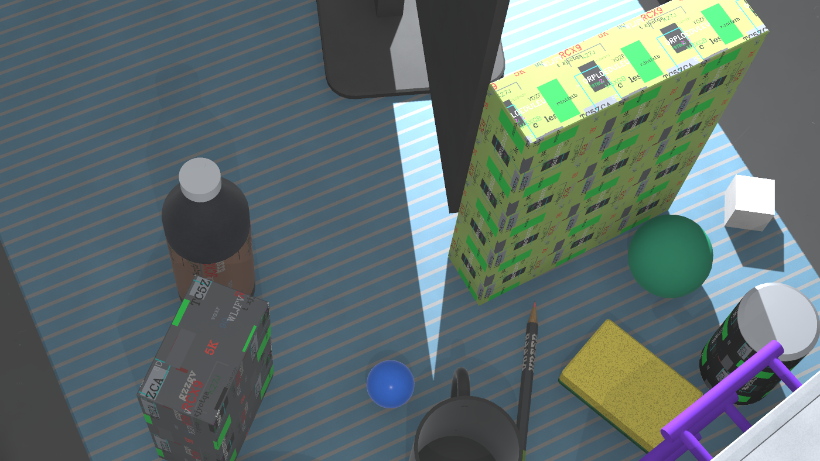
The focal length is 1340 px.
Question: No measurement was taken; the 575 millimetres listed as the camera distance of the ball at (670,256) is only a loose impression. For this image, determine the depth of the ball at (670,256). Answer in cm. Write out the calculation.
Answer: True size ≈ 7.1 cm
Opposite edges: (628, 256), (713, 256)
Size in the image = 713 - 628 = 85 px
Distance = focal length · true size / size in the image = 1340 · 7.1 / 85 = 111.9 cm
